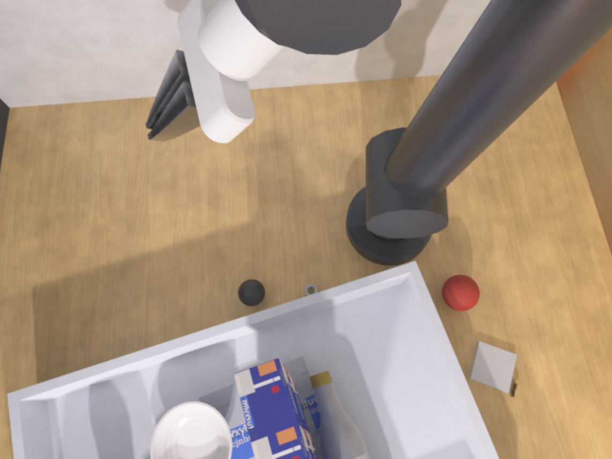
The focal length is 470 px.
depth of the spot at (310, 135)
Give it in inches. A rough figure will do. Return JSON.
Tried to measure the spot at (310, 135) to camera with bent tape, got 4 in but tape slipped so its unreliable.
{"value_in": 34}
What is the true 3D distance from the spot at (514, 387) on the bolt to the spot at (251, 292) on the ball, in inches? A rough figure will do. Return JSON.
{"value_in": 17}
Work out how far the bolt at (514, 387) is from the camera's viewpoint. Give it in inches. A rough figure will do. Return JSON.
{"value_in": 28}
